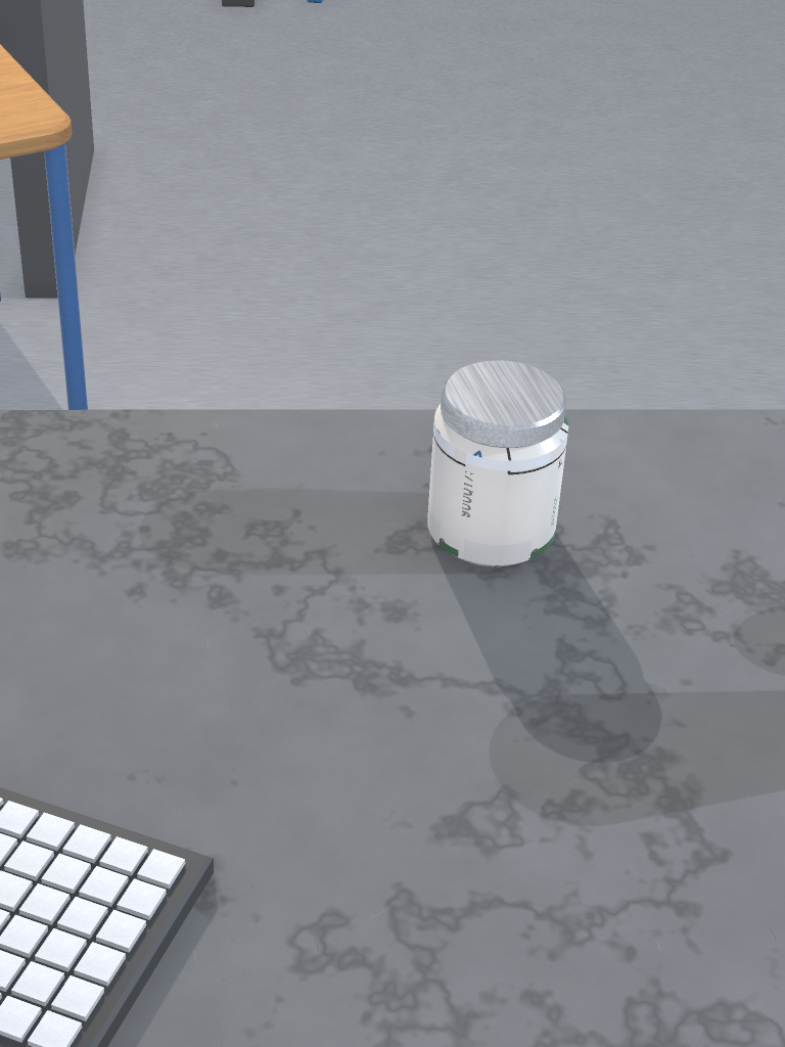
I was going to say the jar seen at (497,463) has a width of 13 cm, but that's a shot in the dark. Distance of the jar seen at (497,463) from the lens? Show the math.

Physical size ≈ 7.4 cm
Endpoints: (431, 459), (563, 468)
Size in the image = √((563 - 431)² + (468 - 459)²) = 132 px
Focal length ≈ 1670 px
Depth = focal length · physical size / size in the image = 1670 · 7.4 / 132 = 93.6 cm
